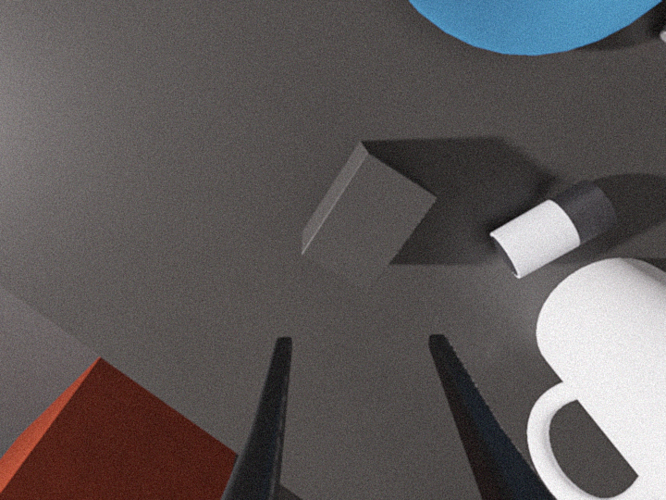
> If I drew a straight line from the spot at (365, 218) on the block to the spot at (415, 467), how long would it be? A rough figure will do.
About 0.19 meters.
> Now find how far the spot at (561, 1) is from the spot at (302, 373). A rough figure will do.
About 0.22 meters.
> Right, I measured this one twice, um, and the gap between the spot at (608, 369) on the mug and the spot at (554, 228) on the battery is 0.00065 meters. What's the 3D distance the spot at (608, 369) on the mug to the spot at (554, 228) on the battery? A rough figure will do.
About 0.07 meters, going by the photo. Is 0.00065 meters a typo?
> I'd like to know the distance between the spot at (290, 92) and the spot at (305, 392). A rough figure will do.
About 0.17 meters.
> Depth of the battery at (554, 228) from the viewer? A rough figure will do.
About 0.21 meters.
